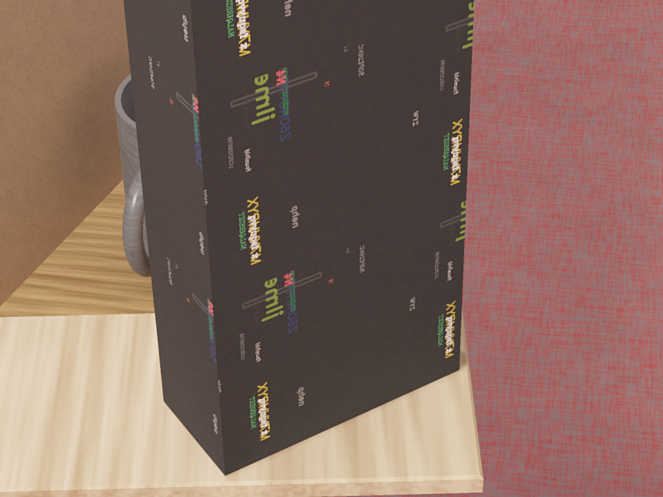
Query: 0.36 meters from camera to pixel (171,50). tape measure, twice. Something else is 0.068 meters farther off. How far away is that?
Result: 0.428 meters
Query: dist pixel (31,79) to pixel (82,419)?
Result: 0.234 meters
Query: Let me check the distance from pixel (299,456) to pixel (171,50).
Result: 0.117 meters
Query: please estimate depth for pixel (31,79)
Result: 0.645 meters
